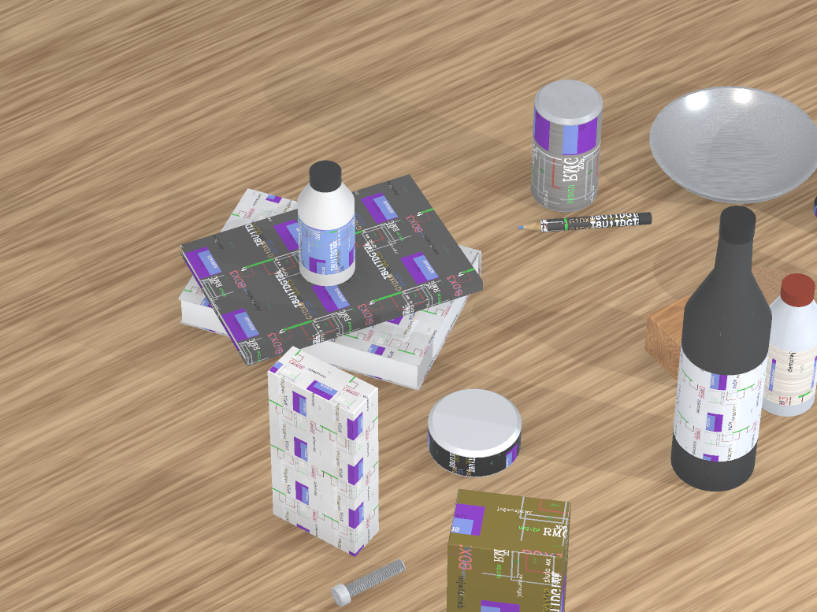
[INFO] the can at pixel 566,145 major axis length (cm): 13
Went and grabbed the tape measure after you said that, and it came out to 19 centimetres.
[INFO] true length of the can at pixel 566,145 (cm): 19
